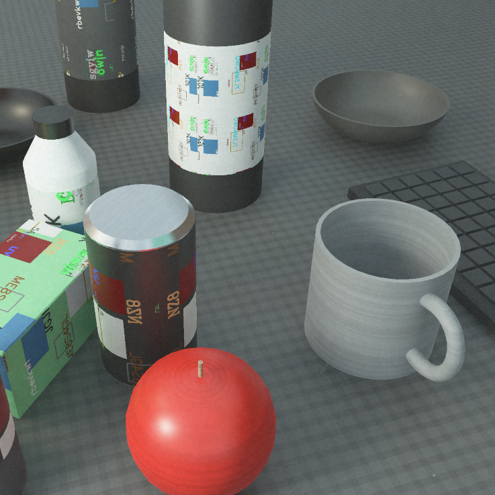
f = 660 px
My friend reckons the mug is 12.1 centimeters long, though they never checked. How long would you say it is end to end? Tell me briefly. The overall length of the mug works out to 12.2 centimeters.
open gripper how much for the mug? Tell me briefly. Width-wise, the mug comes in at 8.7 centimeters.
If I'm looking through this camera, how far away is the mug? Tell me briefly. Relative to the camera, the mug sits at a depth of 40.2 centimeters.
